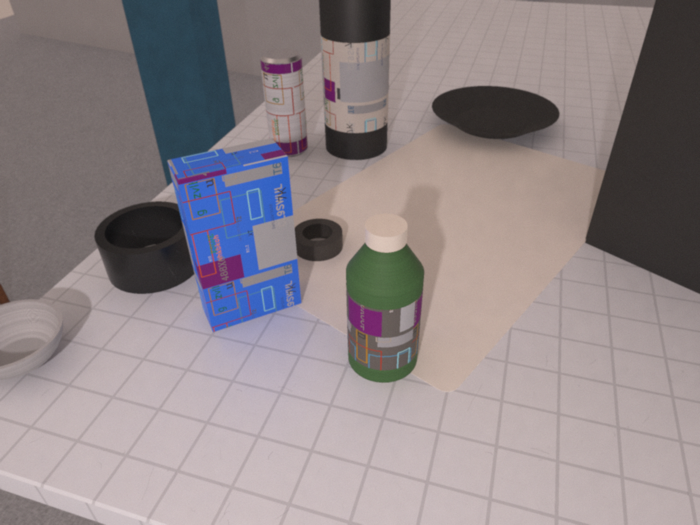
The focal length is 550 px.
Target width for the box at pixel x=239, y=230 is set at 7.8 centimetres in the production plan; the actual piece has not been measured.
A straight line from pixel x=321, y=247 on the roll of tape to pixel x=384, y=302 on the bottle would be 18.6 centimetres long.
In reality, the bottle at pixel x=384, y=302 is 5.6 centimetres wide.
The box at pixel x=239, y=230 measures 8.8 centimetres across.
